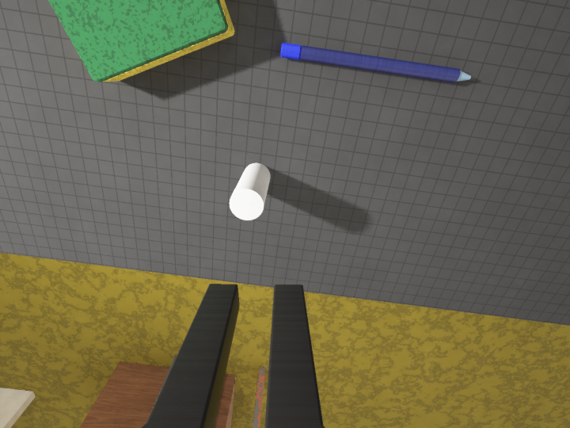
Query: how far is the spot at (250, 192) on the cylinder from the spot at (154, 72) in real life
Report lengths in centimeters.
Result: 12.9 centimeters
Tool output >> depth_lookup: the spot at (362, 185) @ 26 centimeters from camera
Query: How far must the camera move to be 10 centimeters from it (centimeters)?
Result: 16 centimeters
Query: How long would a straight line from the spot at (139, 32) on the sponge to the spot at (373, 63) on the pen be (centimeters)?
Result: 16.1 centimeters
